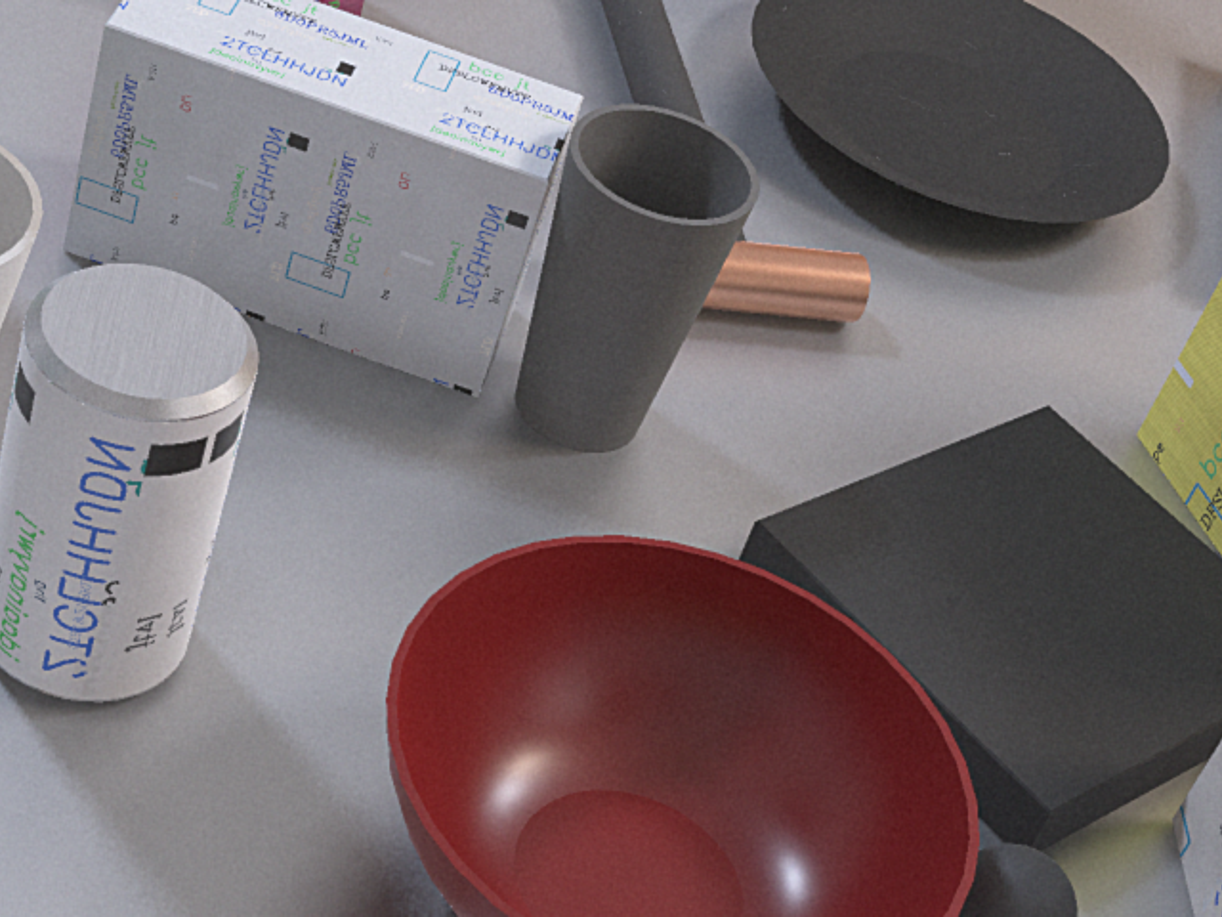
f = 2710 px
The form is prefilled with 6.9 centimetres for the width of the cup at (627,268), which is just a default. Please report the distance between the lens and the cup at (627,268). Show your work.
Physical span: about 5.6 cm
Edge pixels: (542, 263), (705, 297)
Apparent span = sqrt((705 - 542)^2 + (297 - 263)^2) = 167 px
Depth = focal length * physical span / apparent span = 2710 * 5.6 / 167 = 90.9 cm
